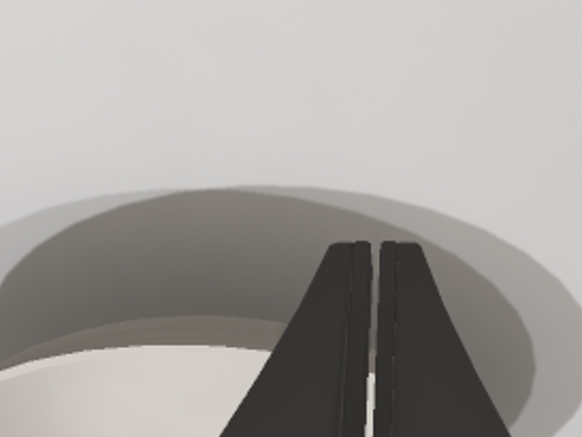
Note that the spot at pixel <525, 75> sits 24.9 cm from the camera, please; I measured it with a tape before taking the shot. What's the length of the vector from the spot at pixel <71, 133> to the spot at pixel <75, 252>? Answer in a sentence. It comes to 5 cm.
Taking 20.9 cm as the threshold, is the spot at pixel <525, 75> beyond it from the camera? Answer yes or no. yes
